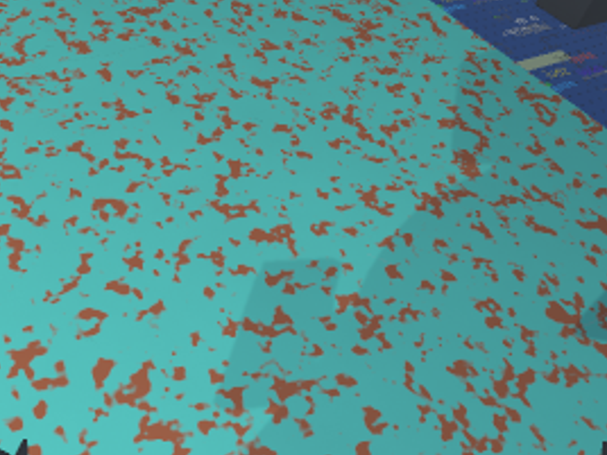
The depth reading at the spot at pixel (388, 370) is 9 inches.
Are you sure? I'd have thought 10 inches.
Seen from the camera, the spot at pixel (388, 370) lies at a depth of 9 inches.
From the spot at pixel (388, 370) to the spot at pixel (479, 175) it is 5 inches.
